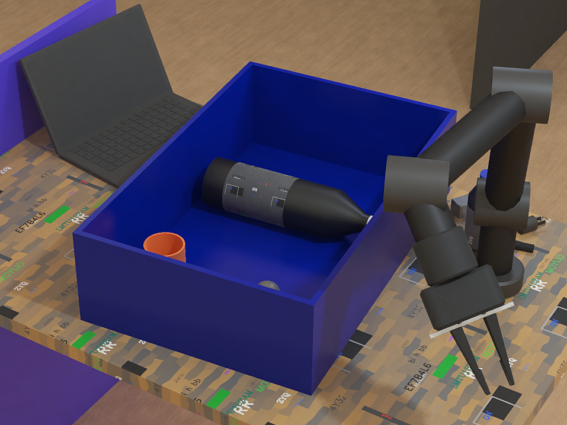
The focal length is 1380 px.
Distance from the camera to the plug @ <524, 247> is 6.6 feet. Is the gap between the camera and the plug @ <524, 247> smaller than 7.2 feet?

yes

